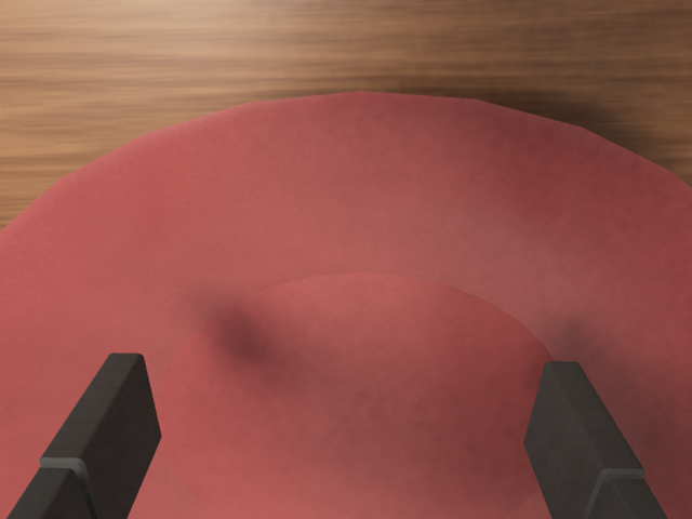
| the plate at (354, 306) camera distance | 0.123 m |
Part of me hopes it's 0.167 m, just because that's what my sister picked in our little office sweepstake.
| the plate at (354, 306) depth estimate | 0.123 m |
